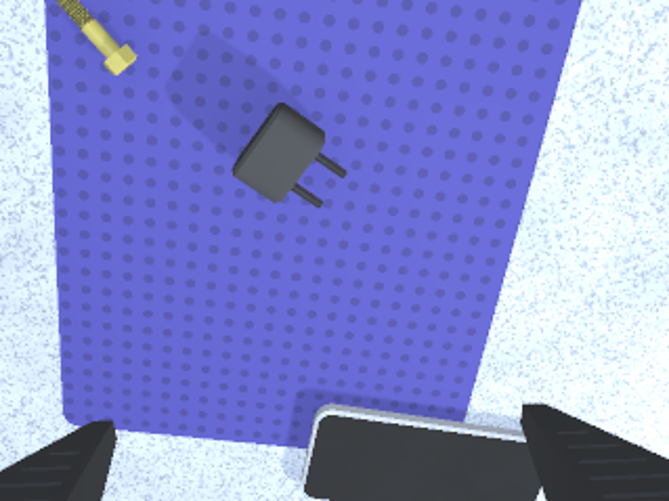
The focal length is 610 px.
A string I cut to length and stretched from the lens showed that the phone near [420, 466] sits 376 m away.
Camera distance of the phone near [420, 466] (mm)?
376 m can't be right. It looks like about 376 millimeters.
